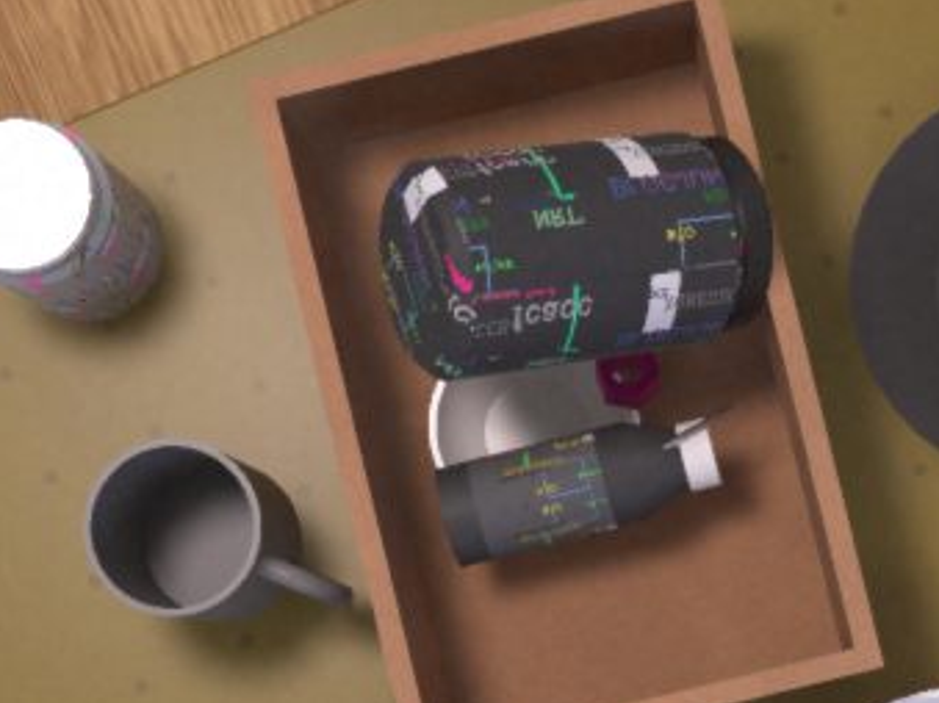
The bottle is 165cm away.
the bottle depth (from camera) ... 165cm.
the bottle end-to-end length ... 16.7cm.
